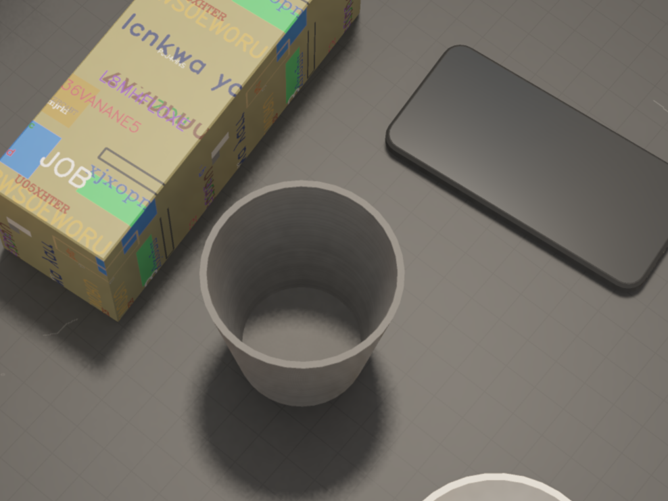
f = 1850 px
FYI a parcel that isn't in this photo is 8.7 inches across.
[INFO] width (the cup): 3 inches
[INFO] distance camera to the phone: 35 inches
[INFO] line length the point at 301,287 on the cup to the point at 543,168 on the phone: 5 inches
